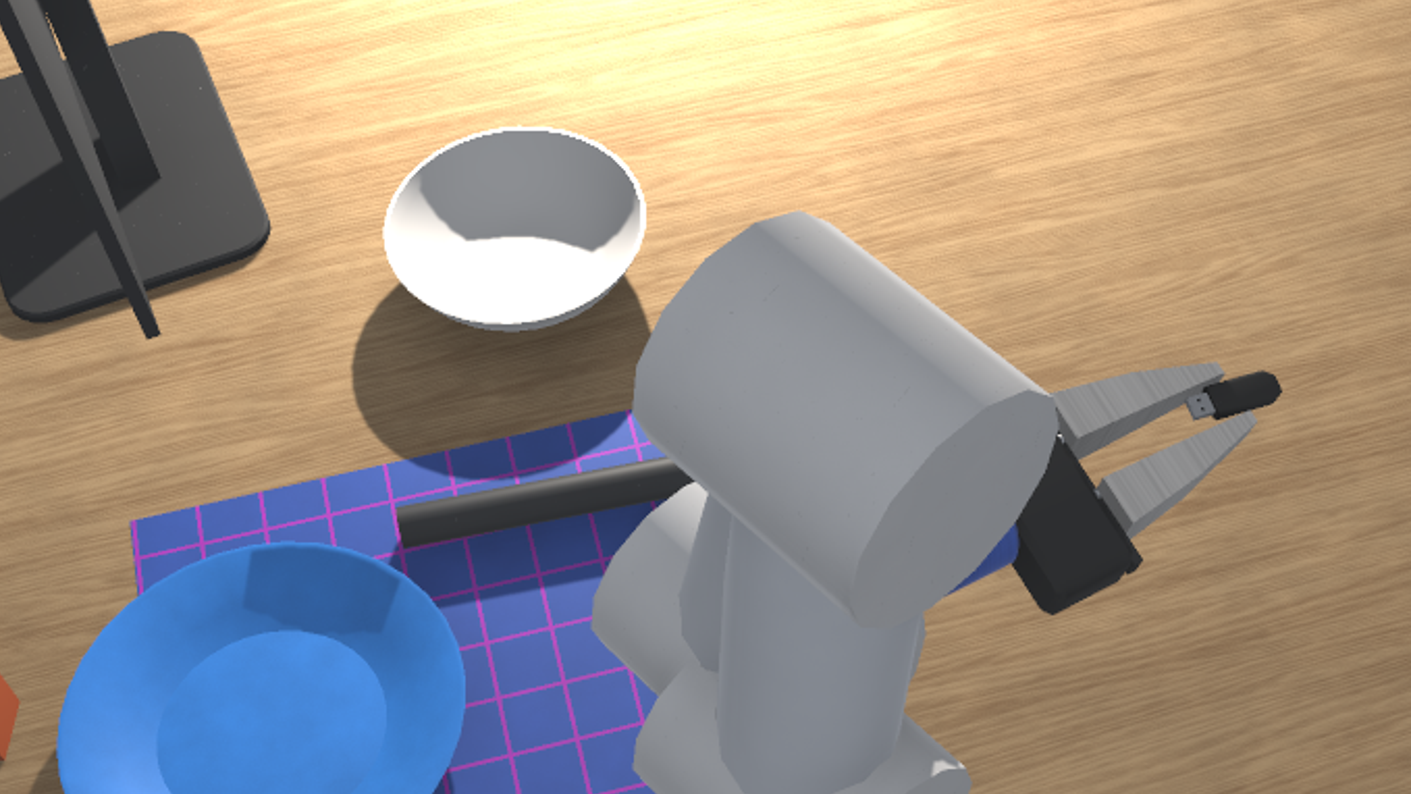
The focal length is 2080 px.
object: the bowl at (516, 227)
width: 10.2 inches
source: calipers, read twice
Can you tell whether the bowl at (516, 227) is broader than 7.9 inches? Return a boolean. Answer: True
